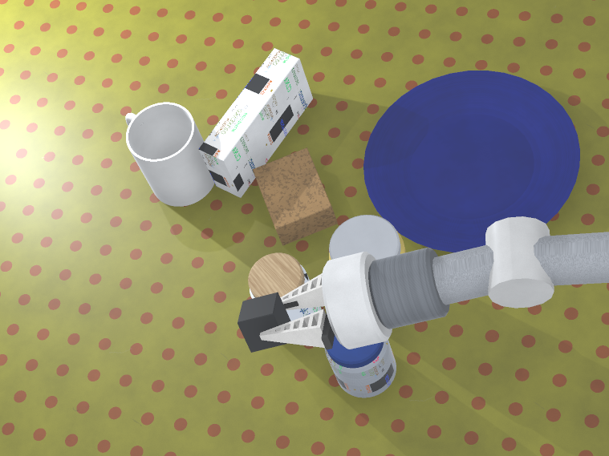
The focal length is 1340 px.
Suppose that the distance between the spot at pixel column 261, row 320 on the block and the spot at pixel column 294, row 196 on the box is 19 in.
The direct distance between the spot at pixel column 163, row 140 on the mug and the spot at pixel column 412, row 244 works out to 14 in.
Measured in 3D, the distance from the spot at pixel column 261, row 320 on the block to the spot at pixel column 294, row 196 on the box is 19 in.
